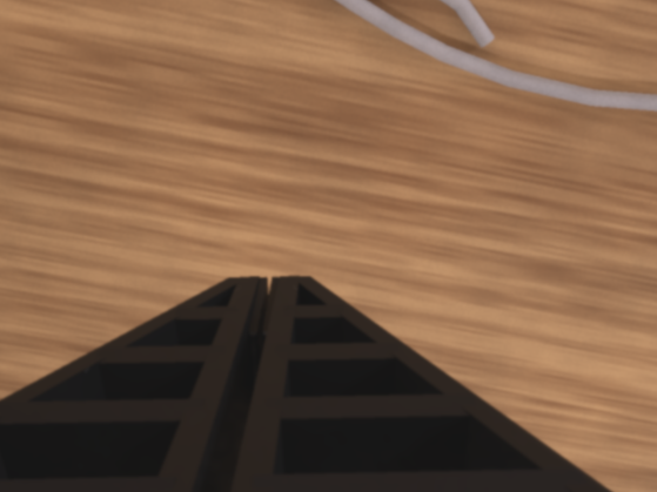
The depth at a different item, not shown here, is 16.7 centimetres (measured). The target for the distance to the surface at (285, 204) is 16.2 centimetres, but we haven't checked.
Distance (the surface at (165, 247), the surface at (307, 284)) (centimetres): 14.6
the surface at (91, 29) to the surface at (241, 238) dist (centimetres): 8.5
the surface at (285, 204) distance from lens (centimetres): 21.8
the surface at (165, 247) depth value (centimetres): 22.7
